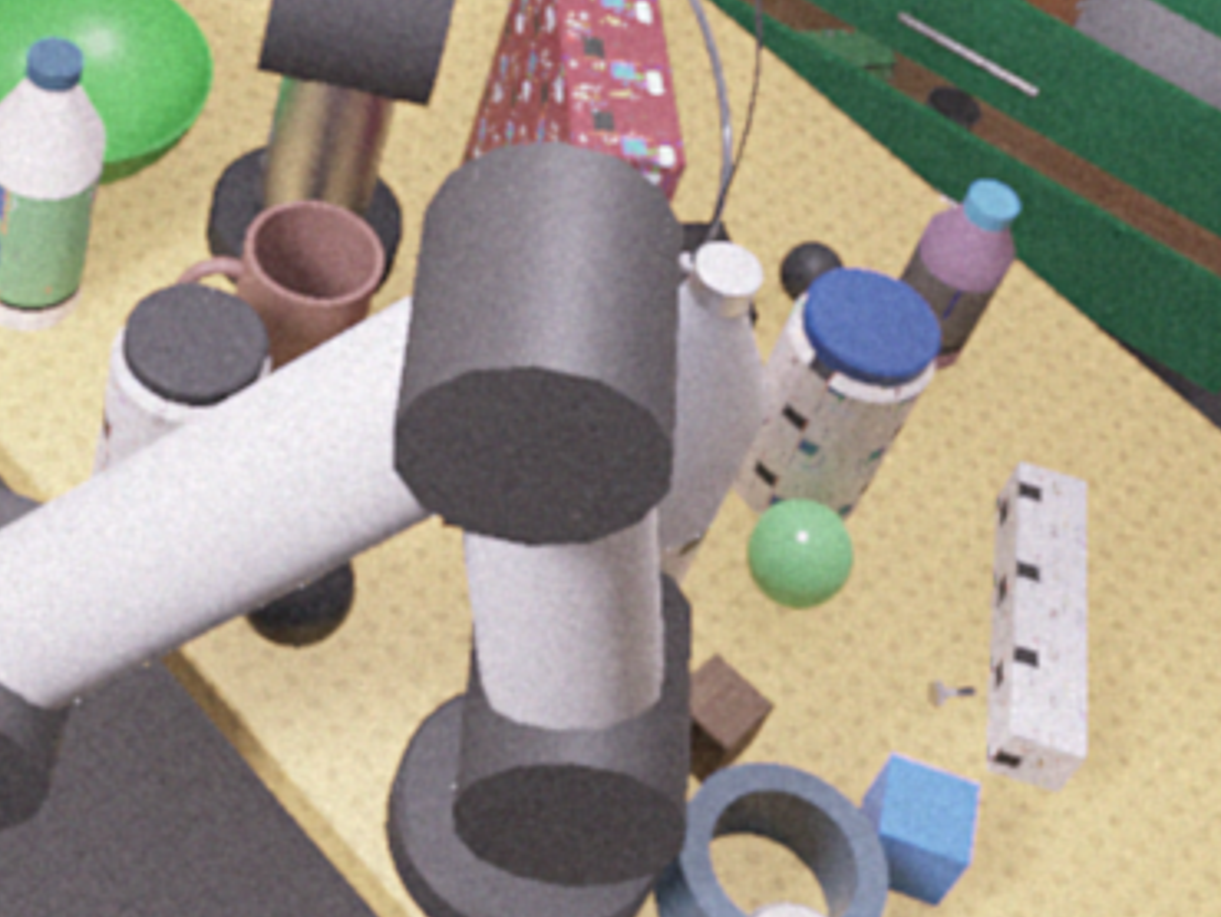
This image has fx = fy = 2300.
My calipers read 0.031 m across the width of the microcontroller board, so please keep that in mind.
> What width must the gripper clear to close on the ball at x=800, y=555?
0.06 m
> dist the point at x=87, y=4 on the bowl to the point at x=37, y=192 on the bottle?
0.25 m
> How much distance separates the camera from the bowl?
1.46 m
